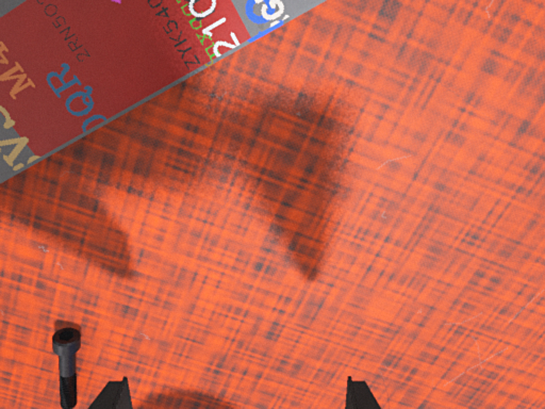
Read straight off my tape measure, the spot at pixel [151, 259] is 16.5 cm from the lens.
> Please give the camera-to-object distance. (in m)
0.165 m
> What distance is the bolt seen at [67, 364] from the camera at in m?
0.177 m
